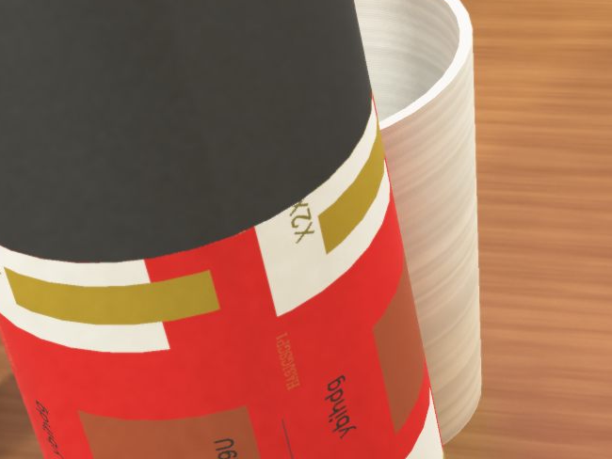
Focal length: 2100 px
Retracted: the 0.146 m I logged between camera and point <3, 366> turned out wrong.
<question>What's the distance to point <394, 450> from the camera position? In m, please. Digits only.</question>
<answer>0.448</answer>
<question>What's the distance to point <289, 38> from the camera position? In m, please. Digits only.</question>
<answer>0.384</answer>
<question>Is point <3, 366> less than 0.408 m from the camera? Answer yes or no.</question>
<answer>No.</answer>
